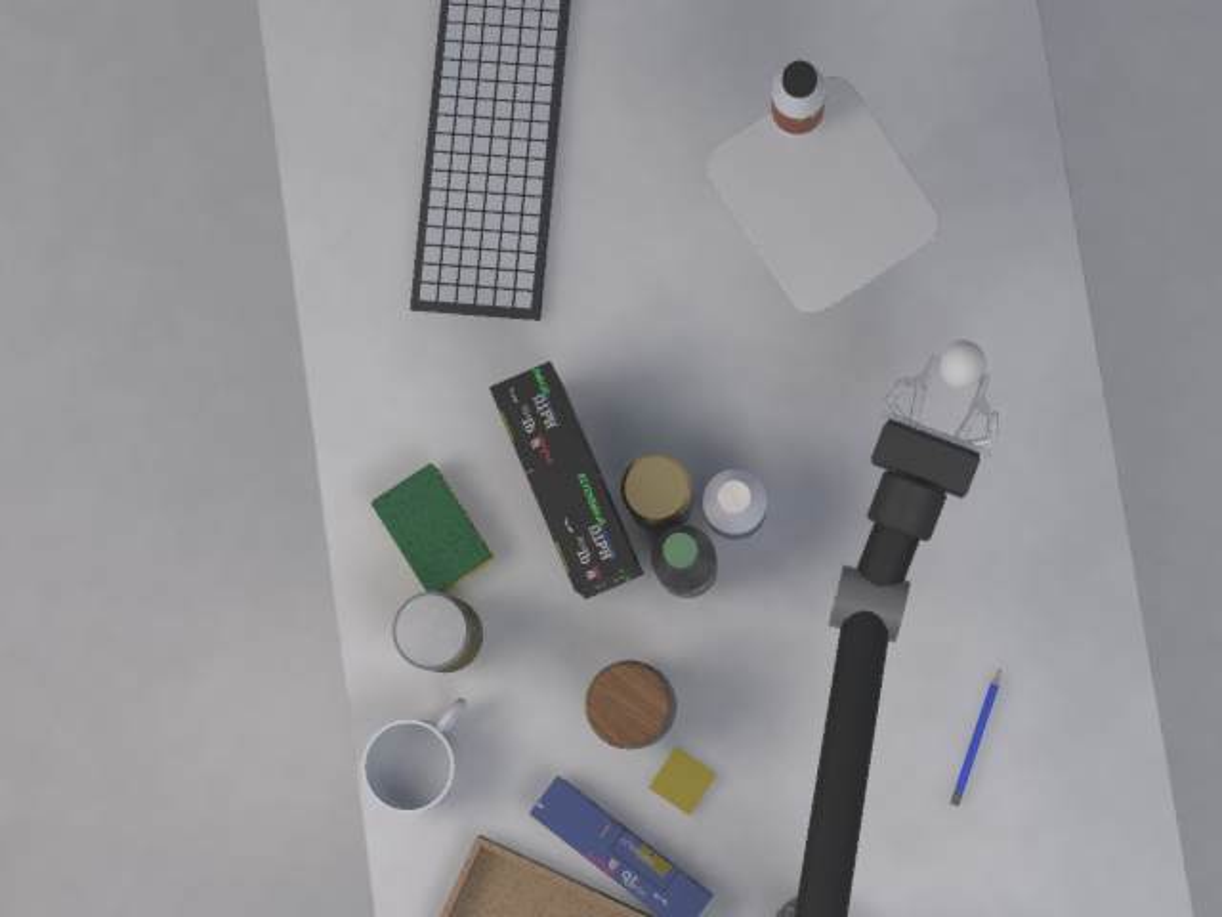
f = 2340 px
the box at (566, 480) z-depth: 2.15m
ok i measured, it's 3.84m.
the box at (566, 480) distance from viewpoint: 3.84m
